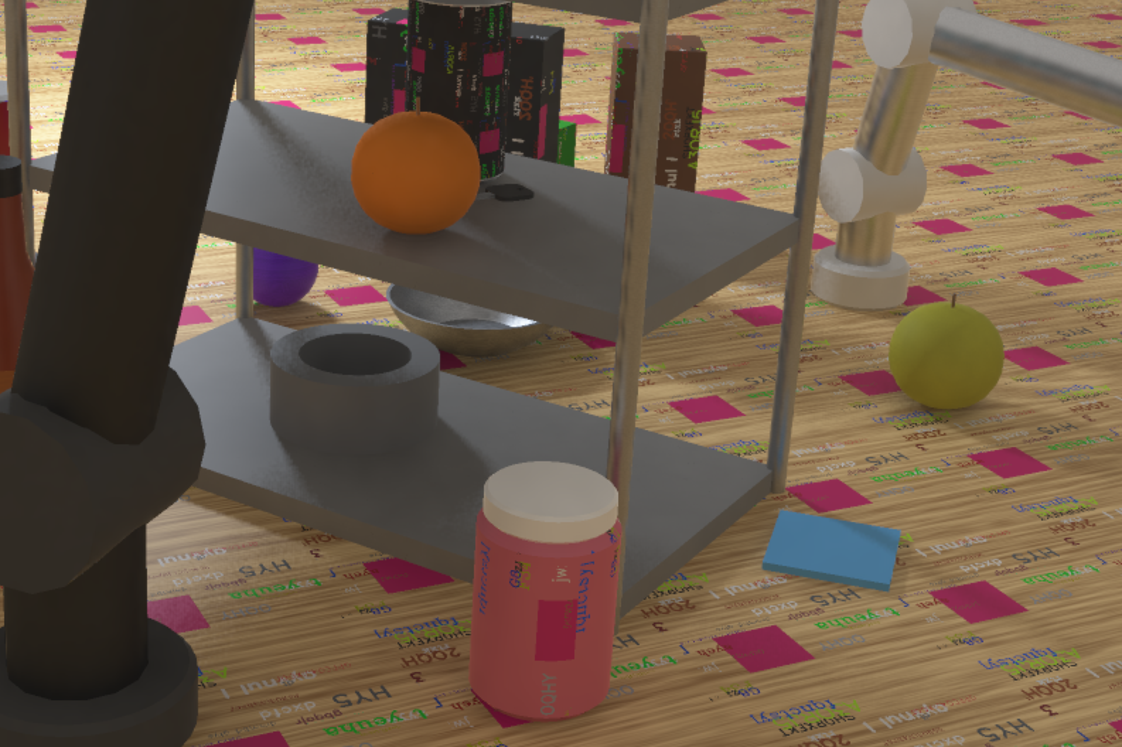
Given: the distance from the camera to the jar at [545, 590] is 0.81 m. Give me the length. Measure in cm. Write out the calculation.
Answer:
Depth ≈ 81.0 cm (as stated)
Opposite edges: (534, 721), (554, 461)
Span in pixels = √((554 - 534)² + (721 - 461)²) = 261 px
Focal length ≈ 1920 px
Real span = depth · span in pixels / focal length = 81.0 · 261 / 1920 = 11.0 cm
